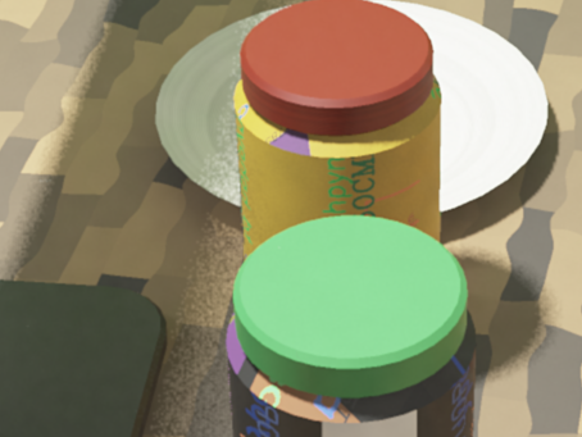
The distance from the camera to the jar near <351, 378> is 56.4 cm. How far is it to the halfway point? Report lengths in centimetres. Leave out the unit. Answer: 28.2
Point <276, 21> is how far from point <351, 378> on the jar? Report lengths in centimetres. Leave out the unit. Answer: 17.9
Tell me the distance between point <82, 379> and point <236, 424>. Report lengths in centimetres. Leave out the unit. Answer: 14.4
